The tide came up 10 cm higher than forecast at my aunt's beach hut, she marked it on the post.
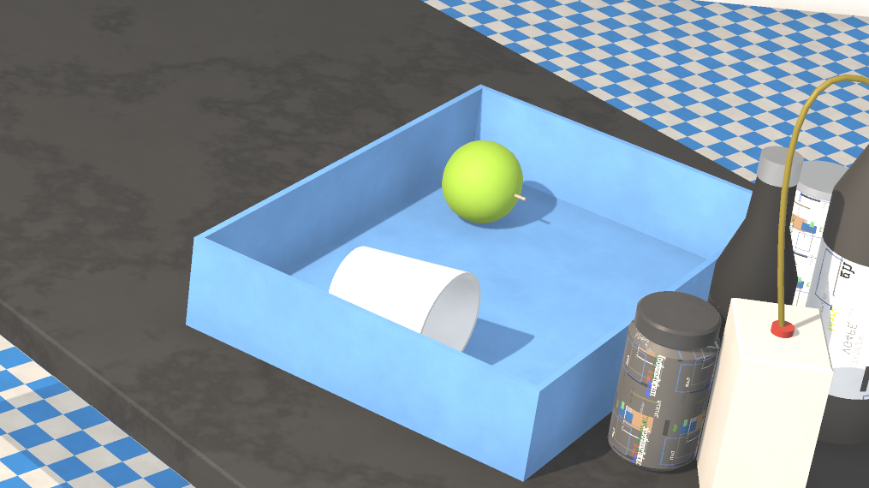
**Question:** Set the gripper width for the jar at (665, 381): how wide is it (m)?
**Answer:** 0.06 m

